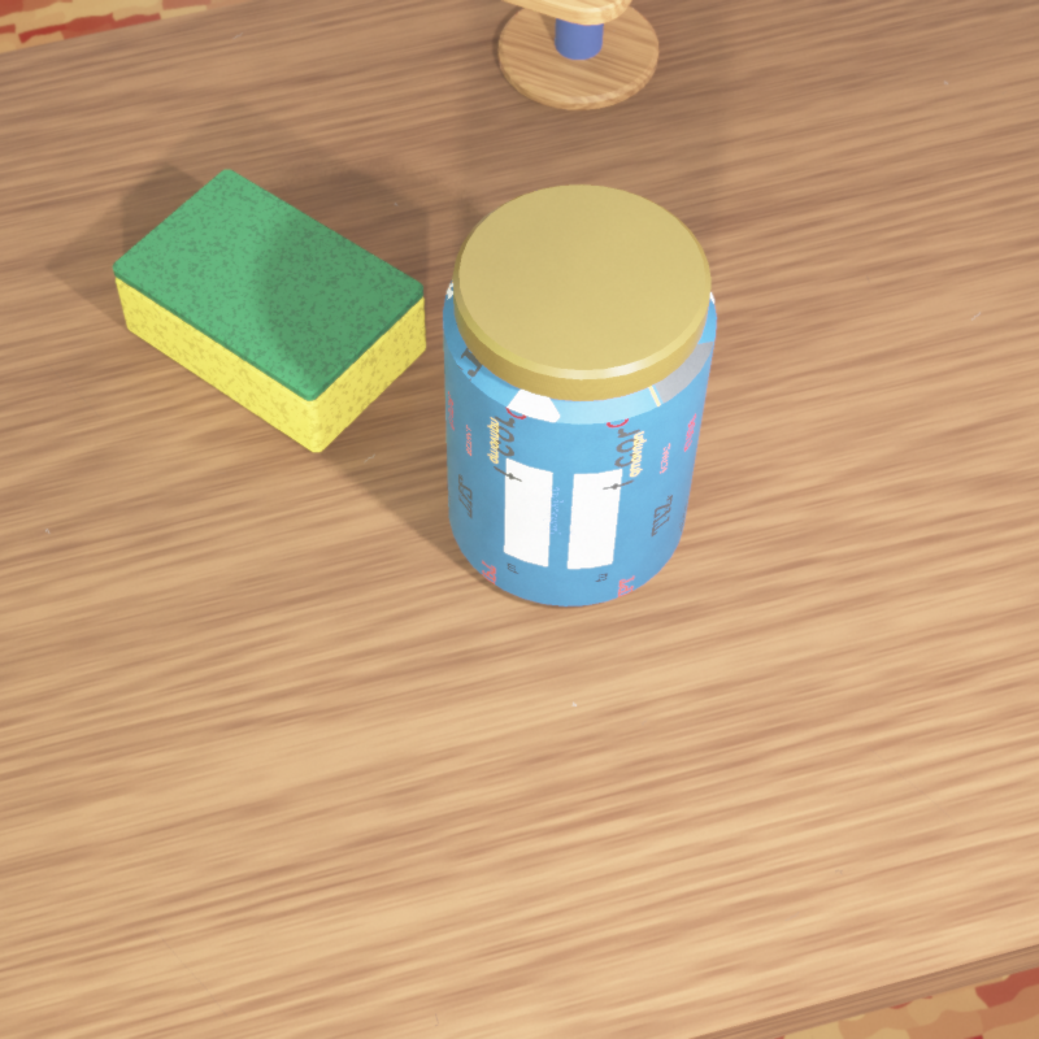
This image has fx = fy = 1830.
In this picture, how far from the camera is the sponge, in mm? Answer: 704
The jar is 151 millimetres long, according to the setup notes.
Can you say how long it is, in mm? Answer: 151
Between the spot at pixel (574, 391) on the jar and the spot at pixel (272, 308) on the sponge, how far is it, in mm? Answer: 178
